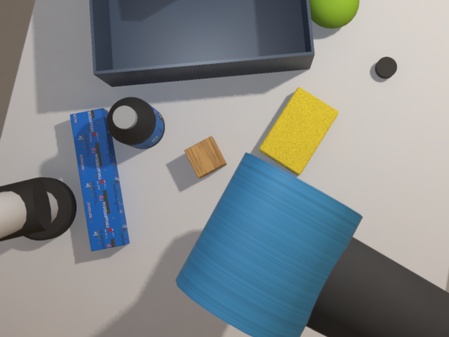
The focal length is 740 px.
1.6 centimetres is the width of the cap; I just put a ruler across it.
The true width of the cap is 1.6 centimetres.
